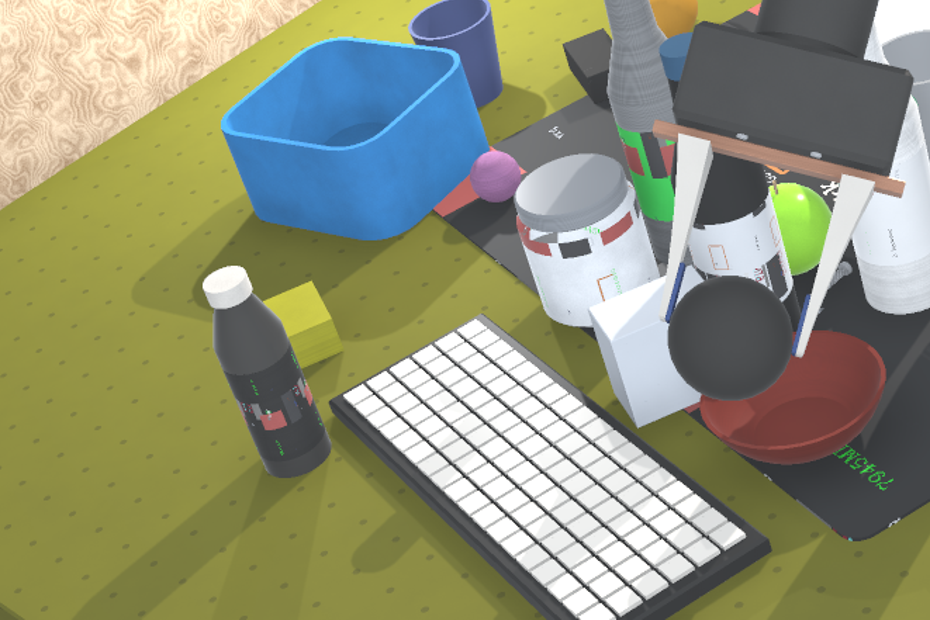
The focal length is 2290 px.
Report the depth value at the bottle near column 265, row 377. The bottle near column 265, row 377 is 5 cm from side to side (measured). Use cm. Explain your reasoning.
Real size = 5.0 cm (your figure)
Opposite edges: (229, 385), (295, 357)
Size in pixels = sqrt((295 - 229)^2 + (385 - 357)^2) = 72 px
Depth = focal length * real size / size in pixels = 2290 * 5.0 / 72 = 159.0 cm
